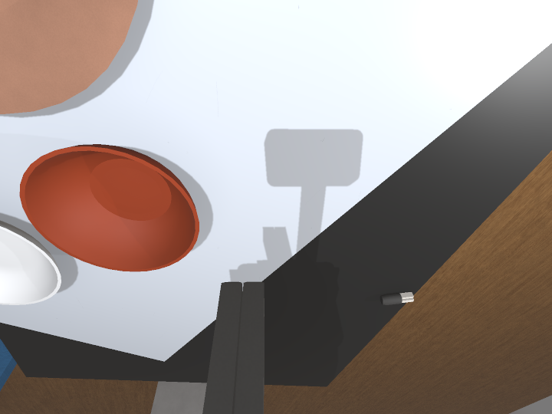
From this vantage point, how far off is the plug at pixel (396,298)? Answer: 35.8cm
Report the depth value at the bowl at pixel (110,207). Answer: 24.8cm
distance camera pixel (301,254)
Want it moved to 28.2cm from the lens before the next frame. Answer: 31cm
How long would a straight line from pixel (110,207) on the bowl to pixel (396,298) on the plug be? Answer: 33.6cm
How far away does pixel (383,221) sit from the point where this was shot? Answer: 28.5cm
